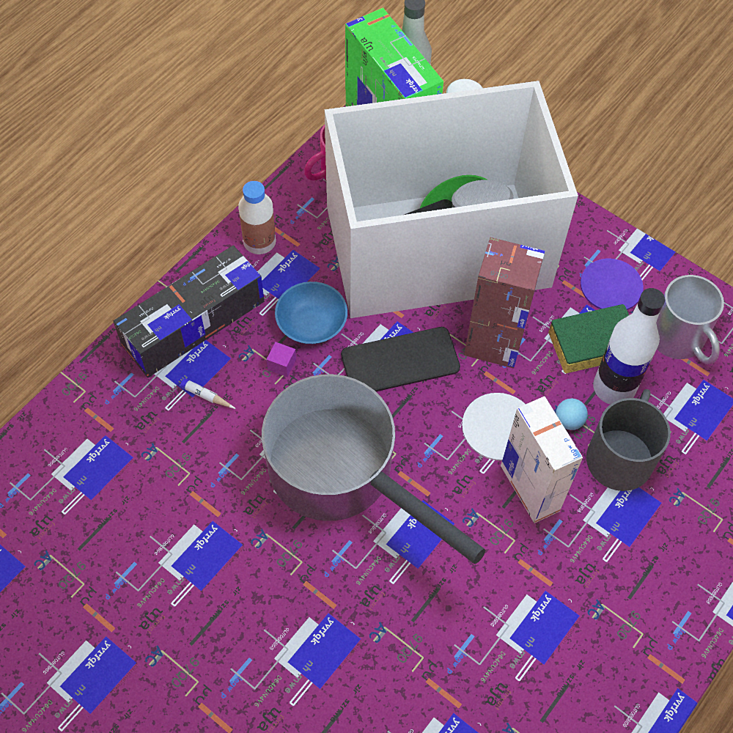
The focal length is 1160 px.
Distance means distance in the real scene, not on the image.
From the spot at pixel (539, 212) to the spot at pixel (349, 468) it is 0.42 m.
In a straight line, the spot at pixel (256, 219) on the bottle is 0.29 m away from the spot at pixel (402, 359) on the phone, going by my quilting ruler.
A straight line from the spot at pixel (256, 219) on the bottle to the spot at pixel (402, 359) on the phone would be 0.29 m long.
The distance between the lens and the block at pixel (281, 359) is 1.62 m.
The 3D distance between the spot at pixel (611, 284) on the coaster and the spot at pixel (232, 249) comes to 0.56 m.
